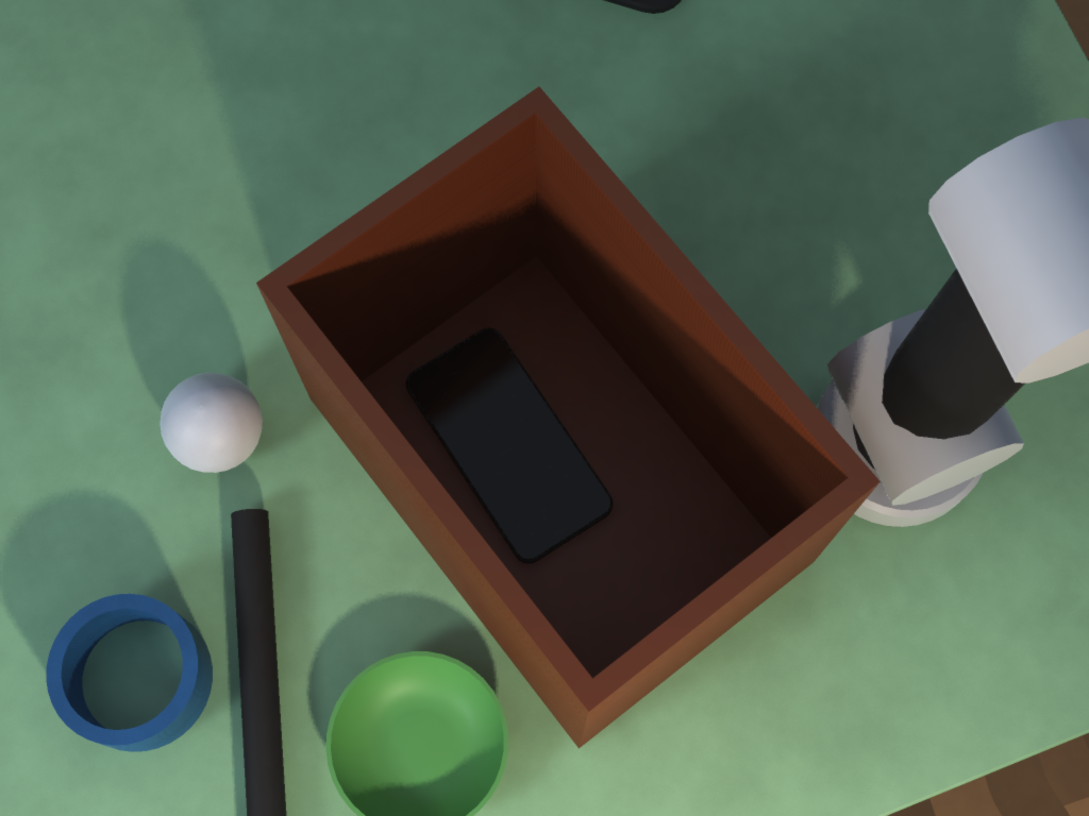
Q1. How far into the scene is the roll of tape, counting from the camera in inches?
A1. 40.4 inches

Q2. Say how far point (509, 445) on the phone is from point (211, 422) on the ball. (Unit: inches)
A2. 7.8 inches

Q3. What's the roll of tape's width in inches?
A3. 4 inches

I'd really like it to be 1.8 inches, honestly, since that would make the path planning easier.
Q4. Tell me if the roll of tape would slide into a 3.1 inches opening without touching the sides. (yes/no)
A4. no

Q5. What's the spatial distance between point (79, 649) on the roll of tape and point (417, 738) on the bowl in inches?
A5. 8.9 inches

